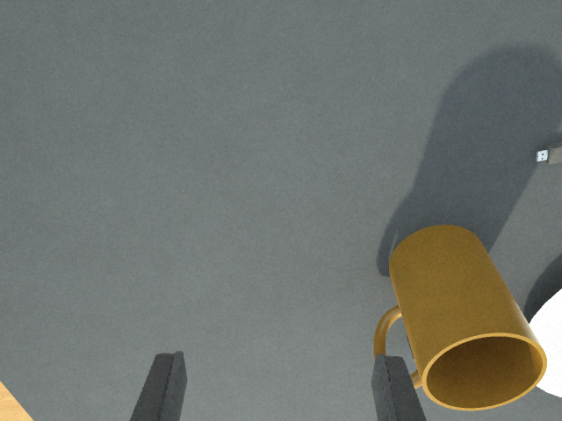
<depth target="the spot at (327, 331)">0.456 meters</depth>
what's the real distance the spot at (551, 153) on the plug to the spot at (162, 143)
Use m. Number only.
0.28
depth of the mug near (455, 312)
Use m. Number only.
0.312
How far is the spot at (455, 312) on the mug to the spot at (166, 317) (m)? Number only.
0.26
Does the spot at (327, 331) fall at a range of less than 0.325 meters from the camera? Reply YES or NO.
NO
